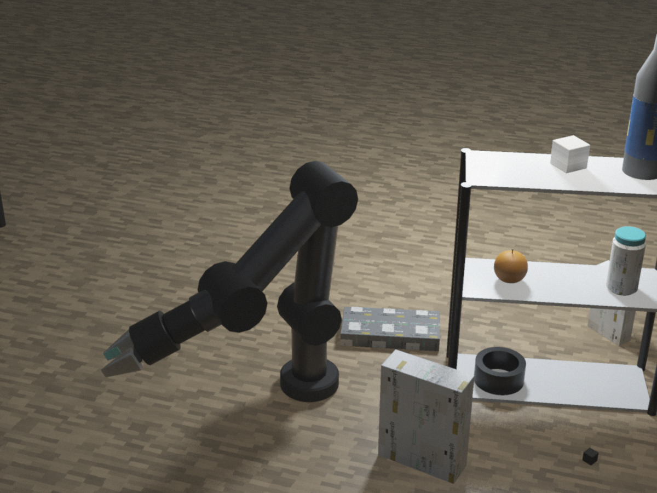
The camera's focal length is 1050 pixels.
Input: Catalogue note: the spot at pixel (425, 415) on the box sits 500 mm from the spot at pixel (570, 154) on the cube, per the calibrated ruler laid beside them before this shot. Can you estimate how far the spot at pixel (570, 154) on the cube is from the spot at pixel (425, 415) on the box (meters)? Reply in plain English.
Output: 0.5 m
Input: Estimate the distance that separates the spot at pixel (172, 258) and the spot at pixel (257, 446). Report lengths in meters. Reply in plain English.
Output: 0.69 m
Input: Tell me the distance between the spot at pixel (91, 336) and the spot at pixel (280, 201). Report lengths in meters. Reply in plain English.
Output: Straight line: 0.7 m.
